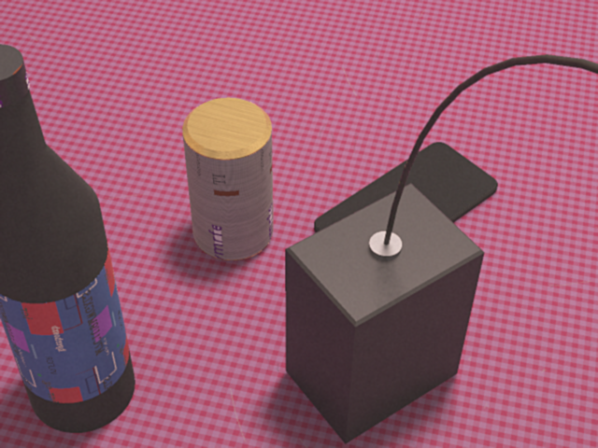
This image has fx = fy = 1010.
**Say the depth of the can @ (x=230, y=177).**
741 mm

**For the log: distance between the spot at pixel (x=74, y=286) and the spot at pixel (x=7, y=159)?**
95 mm

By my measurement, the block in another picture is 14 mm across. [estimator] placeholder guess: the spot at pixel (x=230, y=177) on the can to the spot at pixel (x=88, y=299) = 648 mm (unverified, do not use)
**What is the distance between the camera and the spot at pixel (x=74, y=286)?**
599 mm

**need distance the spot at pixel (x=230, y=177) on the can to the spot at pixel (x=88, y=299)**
168 mm

